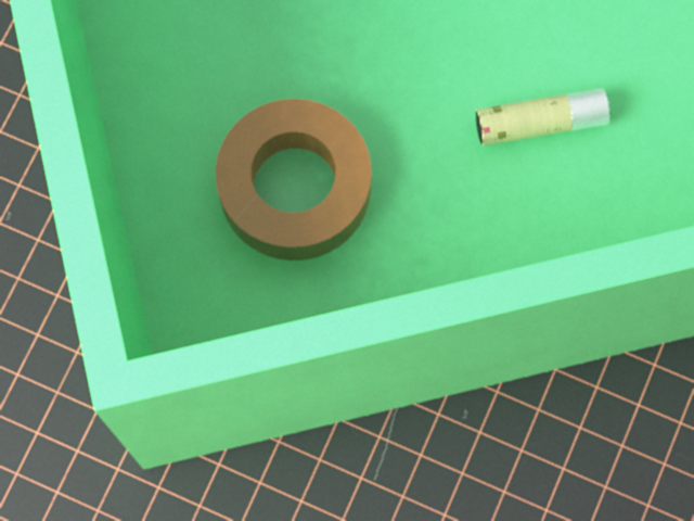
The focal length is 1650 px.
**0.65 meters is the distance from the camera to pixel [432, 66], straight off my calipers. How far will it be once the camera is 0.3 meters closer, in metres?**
That comes to 0.35 meters.

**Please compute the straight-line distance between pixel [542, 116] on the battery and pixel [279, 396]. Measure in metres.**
Straight line: 0.164 meters.

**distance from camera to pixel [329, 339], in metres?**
It's 0.501 meters away.

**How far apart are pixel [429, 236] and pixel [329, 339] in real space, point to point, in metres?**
It comes to 0.14 meters.

